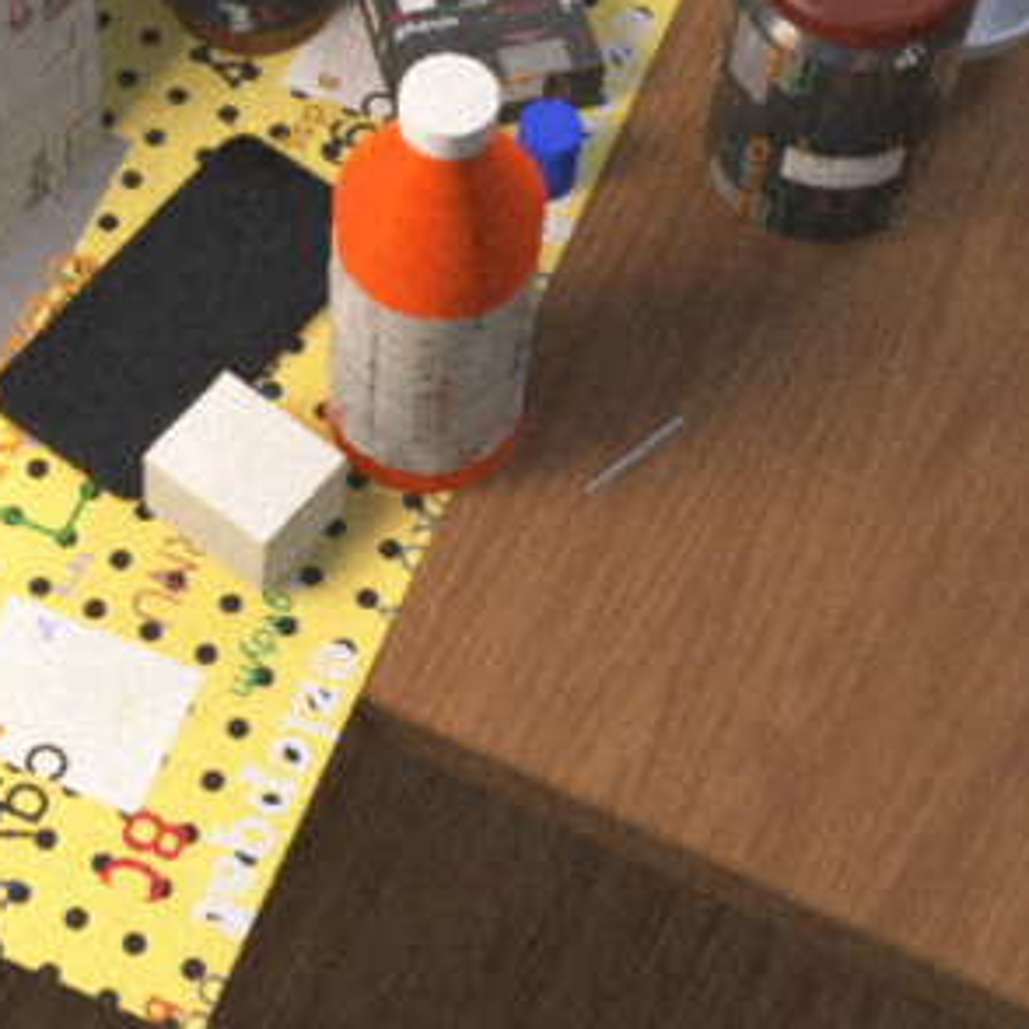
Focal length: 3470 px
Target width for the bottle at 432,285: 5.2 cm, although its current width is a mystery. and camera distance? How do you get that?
Real span ≈ 6.4 cm
Edge pixels: (334, 270), (537, 279)
Span in pixels = sqrt((537 - 334)^2 + (279 - 270)^2) = 203 px
Depth = focal length * real span / span in pixels = 3470 * 6.4 / 203 = 109.4 cm
